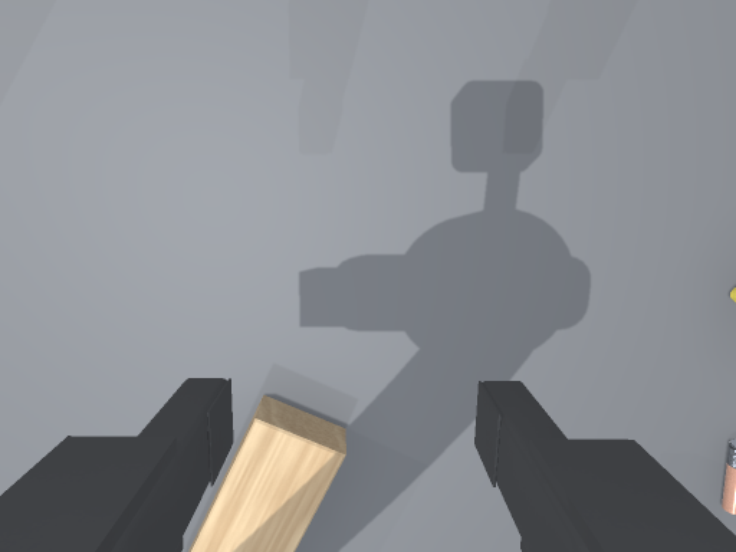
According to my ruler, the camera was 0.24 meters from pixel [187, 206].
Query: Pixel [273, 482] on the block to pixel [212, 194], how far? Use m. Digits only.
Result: 0.149
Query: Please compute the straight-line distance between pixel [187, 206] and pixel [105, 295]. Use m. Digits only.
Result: 0.064
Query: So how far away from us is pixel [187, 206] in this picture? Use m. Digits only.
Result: 0.24
